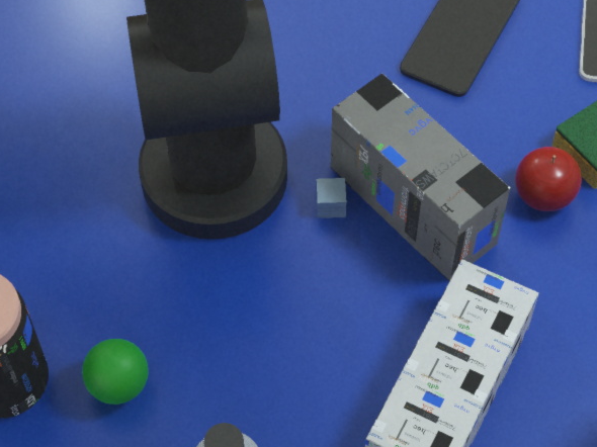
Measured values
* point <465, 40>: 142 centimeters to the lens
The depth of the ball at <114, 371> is 118 centimeters.
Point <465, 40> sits 142 centimeters from the camera.
